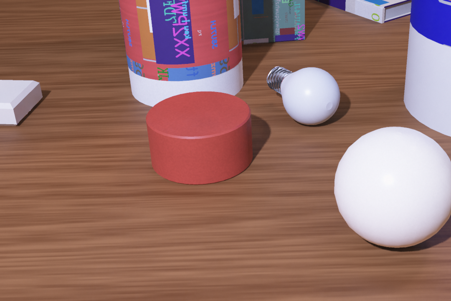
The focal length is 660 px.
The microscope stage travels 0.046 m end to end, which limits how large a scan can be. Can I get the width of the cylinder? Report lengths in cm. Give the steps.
Depth ≈ 26.5 cm
Endpoints: (148, 140), (251, 135)
Size in the image = √((251 − 148)² + (140 − 135)²) = 103 px
Actual size = depth × size in the image ÷ focal length = 26.5 × 103 ÷ 660 = 4.1 cm
